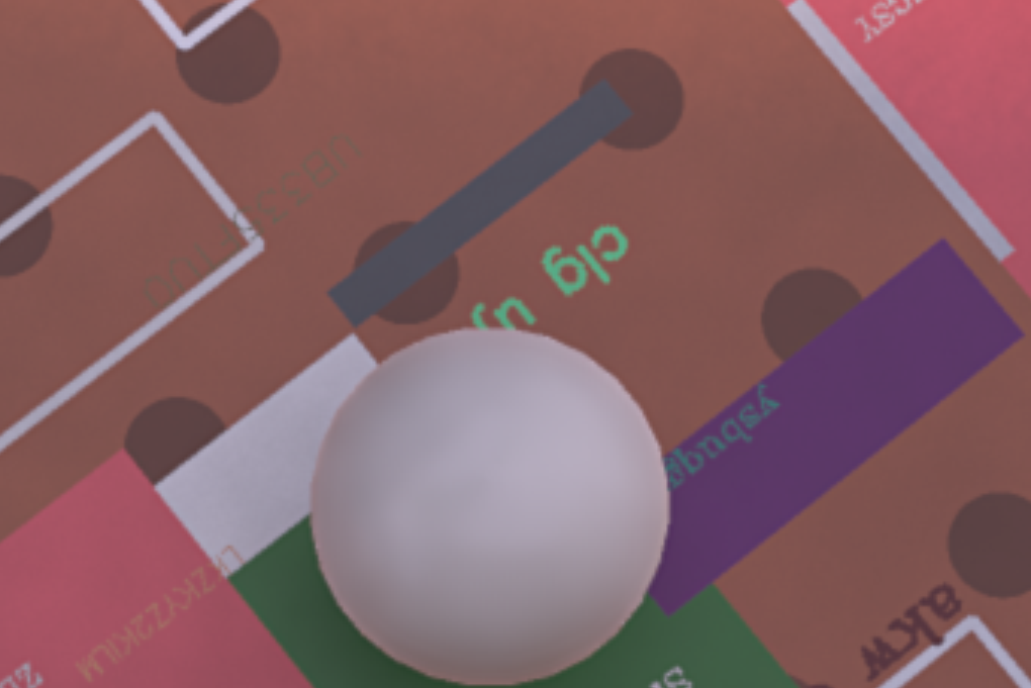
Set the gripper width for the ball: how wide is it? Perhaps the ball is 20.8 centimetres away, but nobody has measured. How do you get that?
Depth ≈ 71.6 cm
Edges: (313, 506), (665, 506)
Size in pixels = 665 - 313 = 352 px
Focal length ≈ 4590 px
True size = depth * size in pixels / focal length = 71.6 * 352 / 4590 = 5.5 cm
